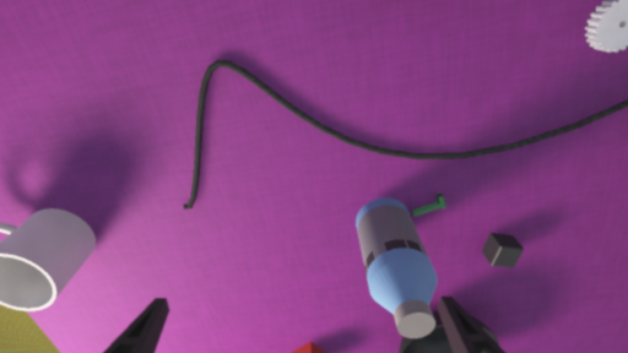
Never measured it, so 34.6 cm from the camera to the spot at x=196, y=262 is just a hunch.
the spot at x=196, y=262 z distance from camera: 43.7 cm
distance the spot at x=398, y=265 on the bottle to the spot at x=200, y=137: 22.2 cm
